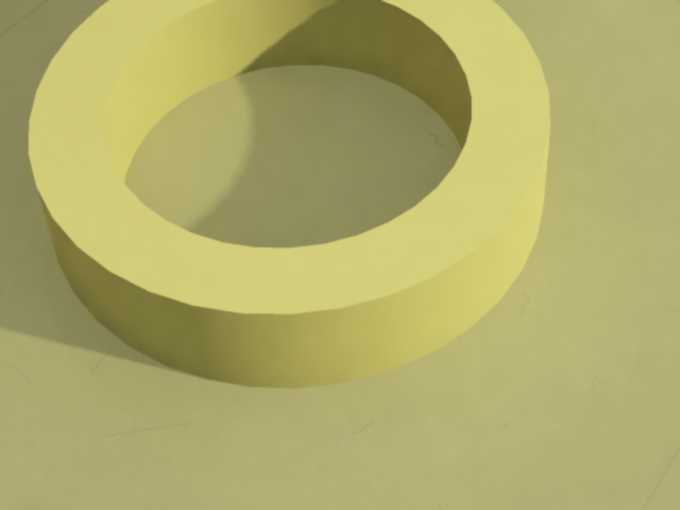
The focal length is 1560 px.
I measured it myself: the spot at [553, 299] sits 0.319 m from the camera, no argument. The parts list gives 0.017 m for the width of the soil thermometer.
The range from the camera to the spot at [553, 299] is 0.319 m.
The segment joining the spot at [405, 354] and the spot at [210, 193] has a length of 0.063 m.
